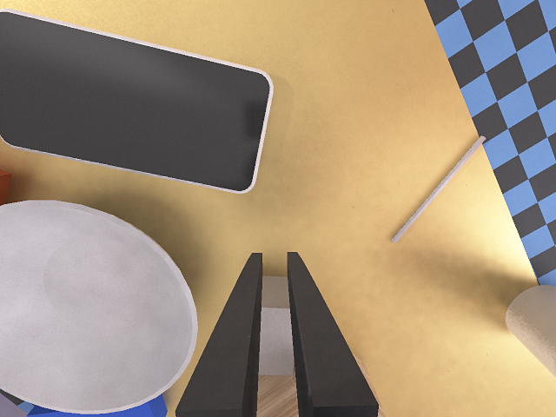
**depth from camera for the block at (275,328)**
6.3 in

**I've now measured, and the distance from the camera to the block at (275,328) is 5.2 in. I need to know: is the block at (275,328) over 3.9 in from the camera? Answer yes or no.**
yes

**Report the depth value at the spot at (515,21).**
4.8 in

